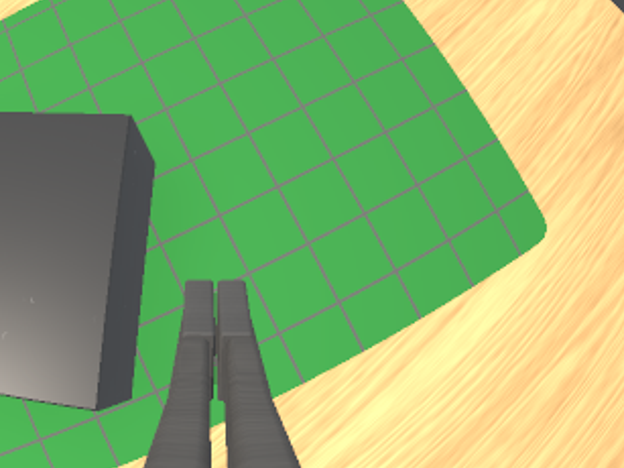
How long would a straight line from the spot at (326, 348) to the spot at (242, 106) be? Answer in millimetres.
121 mm
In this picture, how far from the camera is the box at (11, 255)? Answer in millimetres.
188 mm
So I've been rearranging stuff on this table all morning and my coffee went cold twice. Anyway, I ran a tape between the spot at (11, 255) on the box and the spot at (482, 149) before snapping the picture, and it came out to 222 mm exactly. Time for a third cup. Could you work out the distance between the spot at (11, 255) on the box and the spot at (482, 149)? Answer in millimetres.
222 mm
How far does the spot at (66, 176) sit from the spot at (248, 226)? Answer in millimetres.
90 mm
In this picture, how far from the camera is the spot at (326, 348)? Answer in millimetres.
252 mm
